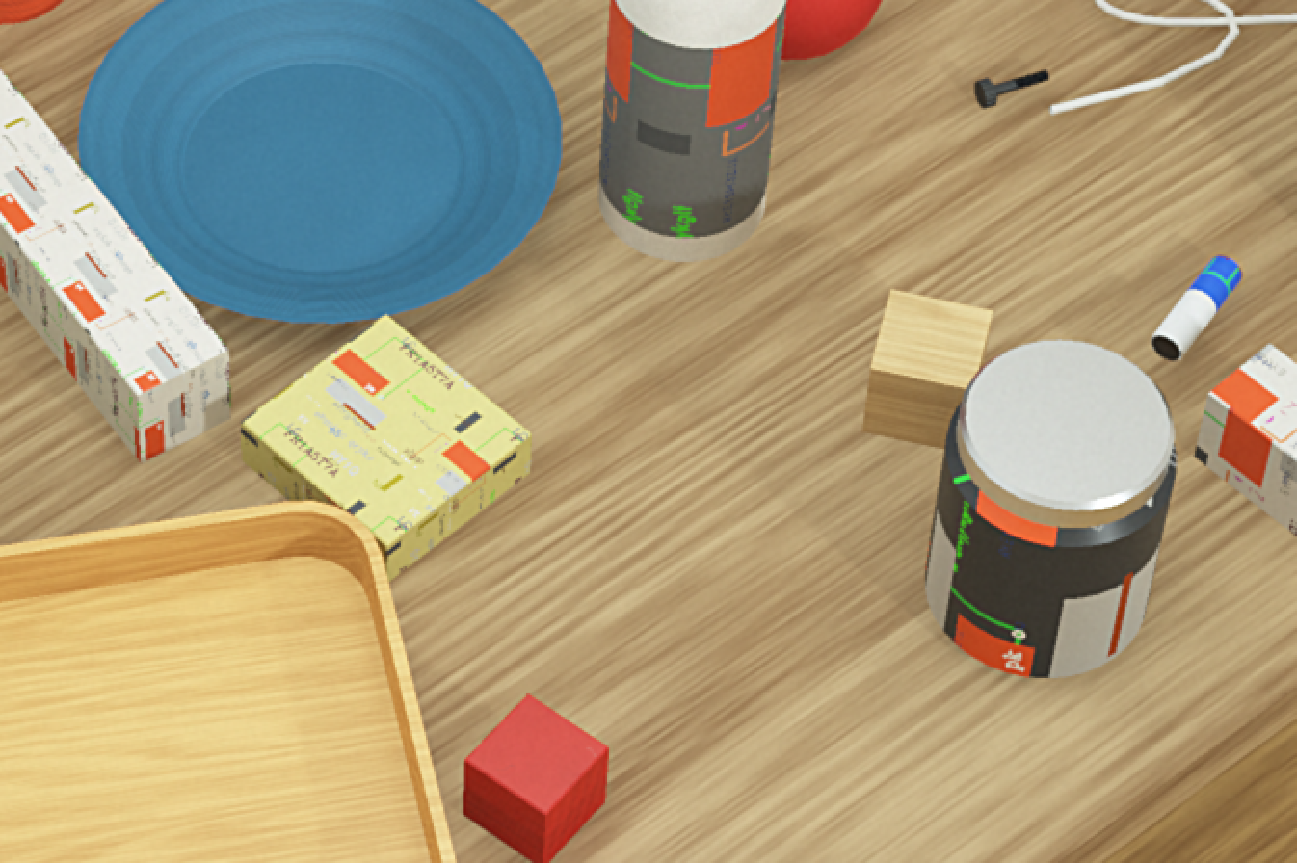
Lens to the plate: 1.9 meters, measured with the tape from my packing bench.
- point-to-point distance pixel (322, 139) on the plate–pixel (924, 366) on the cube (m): 0.27
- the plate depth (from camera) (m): 1.9
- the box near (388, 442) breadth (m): 0.08
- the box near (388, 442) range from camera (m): 1.78
